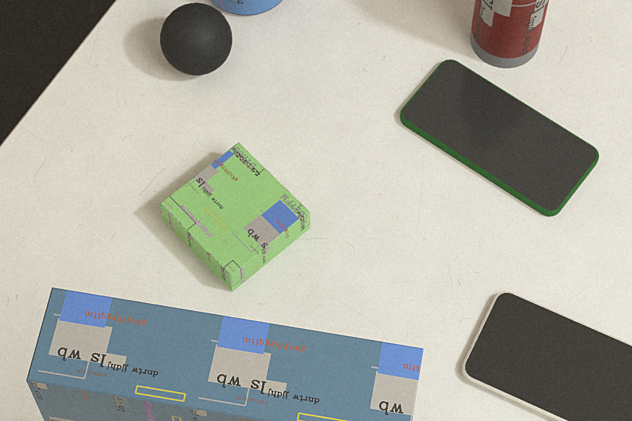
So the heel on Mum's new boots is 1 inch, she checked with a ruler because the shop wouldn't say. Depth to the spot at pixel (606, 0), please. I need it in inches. I'd say 51.4 inches.
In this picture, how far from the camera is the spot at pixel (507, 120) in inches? About 49 inches.
